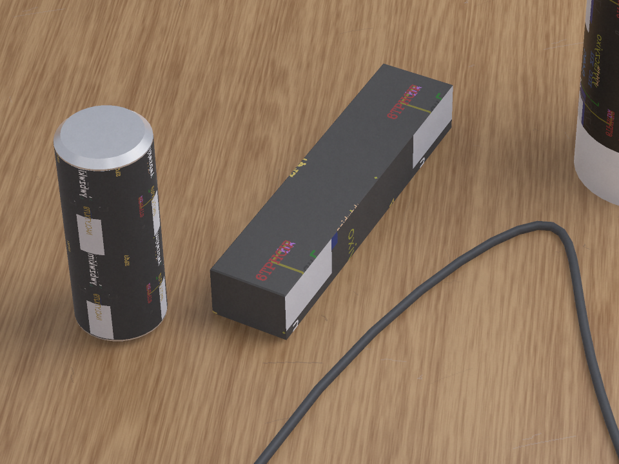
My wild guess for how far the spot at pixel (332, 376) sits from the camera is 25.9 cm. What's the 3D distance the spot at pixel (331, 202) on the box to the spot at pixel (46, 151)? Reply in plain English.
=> The direct distance between the spot at pixel (331, 202) on the box and the spot at pixel (46, 151) works out to 20.2 cm.
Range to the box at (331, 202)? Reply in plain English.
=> The box at (331, 202) sits 126.9 cm from the camera.
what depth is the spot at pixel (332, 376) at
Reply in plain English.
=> Seen from the camera, the spot at pixel (332, 376) lies at a depth of 120.6 cm.
